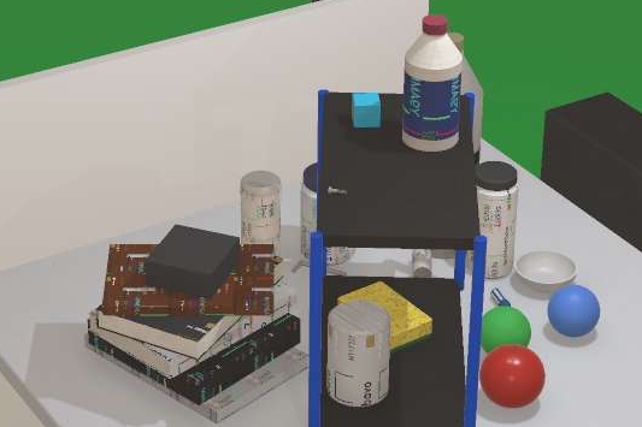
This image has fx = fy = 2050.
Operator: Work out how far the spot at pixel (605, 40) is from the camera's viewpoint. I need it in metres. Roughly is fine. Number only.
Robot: 5
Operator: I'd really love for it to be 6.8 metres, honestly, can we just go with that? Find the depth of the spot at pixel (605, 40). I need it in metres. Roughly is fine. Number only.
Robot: 5
